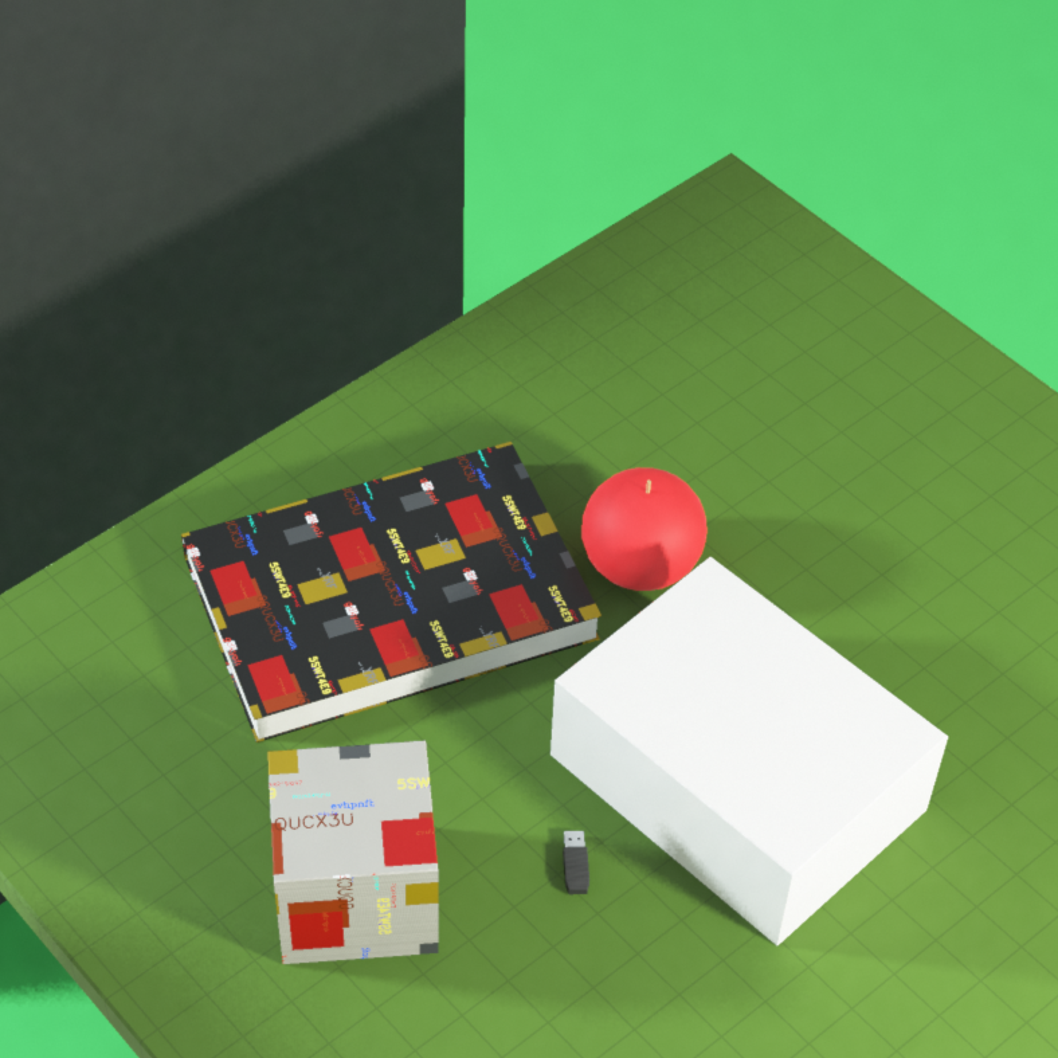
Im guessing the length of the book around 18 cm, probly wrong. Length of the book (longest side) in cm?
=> 24 cm
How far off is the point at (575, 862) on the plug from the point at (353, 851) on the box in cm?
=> 16 cm
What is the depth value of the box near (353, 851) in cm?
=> 133 cm
